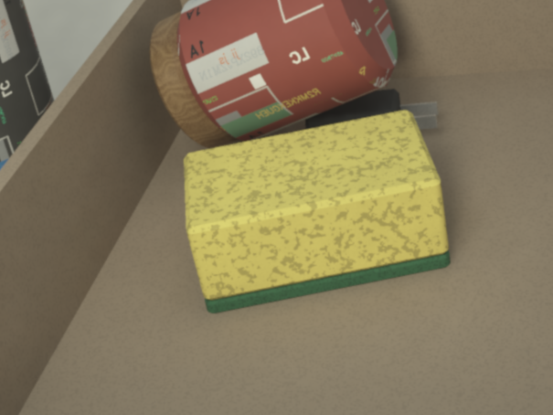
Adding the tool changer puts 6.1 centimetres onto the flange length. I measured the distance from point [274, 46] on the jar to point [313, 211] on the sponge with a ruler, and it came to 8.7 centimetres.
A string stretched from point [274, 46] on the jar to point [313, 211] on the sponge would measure 8.7 centimetres.
